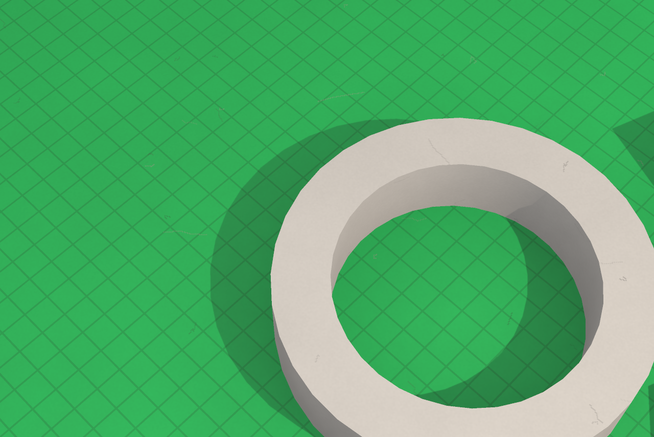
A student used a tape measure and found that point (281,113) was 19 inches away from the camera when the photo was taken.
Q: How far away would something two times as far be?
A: 38 inches
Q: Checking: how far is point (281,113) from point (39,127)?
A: 4.1 inches
